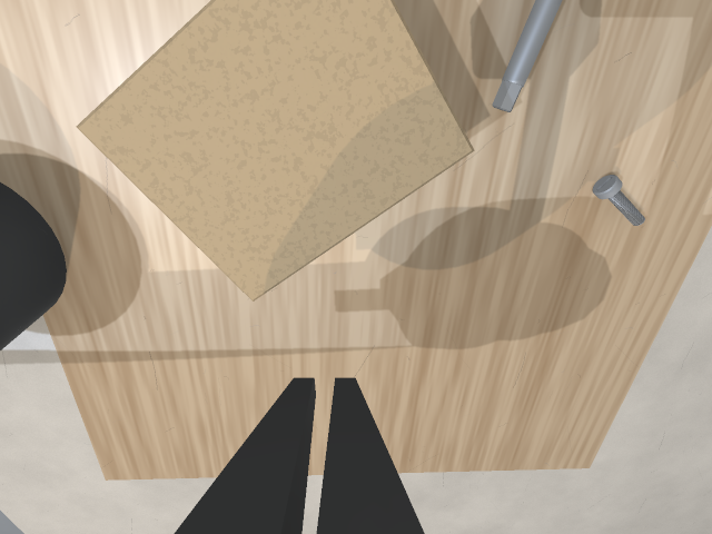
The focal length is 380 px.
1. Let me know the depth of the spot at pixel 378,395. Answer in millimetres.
Along the camera's viewing axis, the spot at pixel 378,395 is 238 millimetres out.
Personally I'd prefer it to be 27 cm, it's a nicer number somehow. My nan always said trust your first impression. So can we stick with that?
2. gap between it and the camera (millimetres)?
The camera depth at the spot at pixel 378,395 is 238 millimetres.
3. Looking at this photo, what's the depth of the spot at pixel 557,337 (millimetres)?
The distance between the lens and the spot at pixel 557,337 is 226 millimetres.
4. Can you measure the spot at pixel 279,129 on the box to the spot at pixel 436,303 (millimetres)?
From the spot at pixel 279,129 on the box to the spot at pixel 436,303 it is 140 millimetres.
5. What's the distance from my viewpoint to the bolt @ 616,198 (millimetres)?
The bolt @ 616,198 sits 179 millimetres from the camera.
